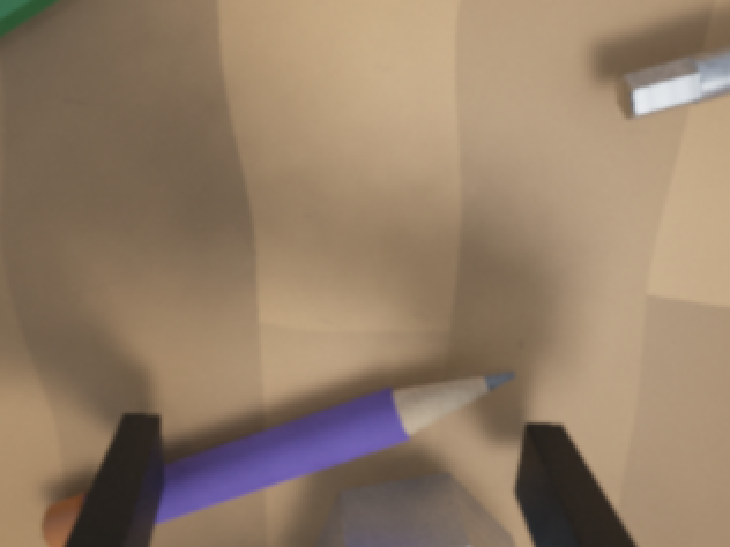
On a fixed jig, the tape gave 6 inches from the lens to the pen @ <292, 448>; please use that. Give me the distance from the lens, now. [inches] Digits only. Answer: 6
